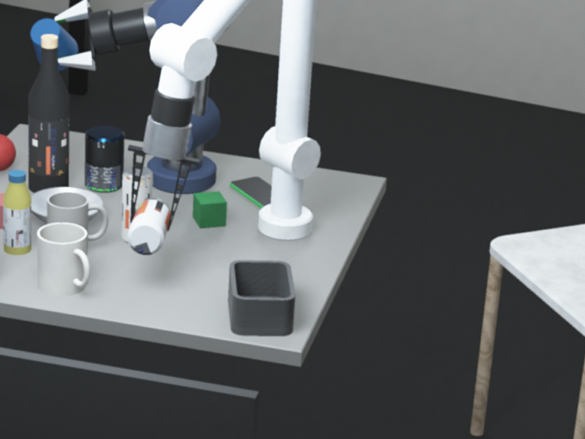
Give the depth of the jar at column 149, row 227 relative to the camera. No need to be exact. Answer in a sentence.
It's about 3.1 meters away.
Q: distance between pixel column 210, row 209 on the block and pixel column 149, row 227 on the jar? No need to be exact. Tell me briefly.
Close to 0.3 meters.
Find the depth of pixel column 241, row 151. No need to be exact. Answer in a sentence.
The depth is 5.5 meters.
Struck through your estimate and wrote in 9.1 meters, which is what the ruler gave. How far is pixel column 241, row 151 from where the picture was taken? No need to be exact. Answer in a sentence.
That's 9.1 meters.
